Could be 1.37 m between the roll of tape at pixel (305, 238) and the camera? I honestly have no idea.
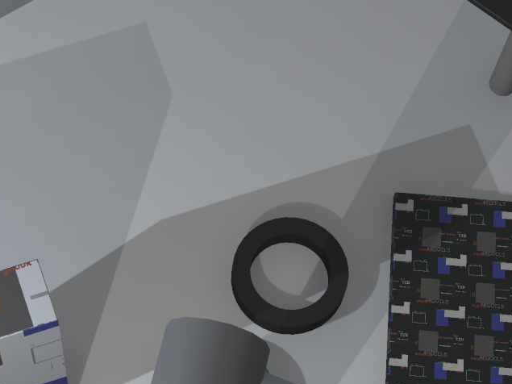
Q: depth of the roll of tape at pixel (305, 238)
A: about 1.65 m
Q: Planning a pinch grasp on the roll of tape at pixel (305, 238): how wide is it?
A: about 0.11 m
